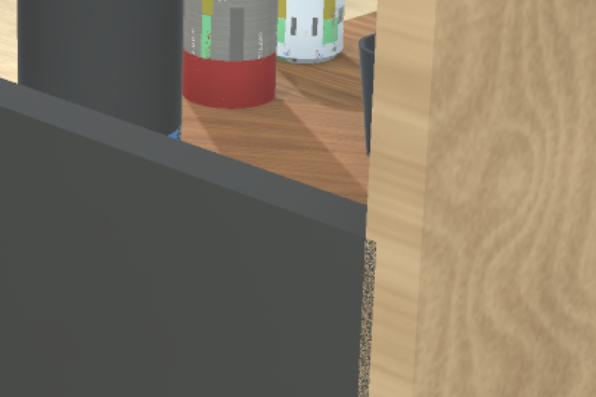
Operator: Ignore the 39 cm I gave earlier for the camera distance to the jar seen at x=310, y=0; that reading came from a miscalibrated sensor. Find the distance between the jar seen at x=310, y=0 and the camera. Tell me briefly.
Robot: Roughly 161 cm.
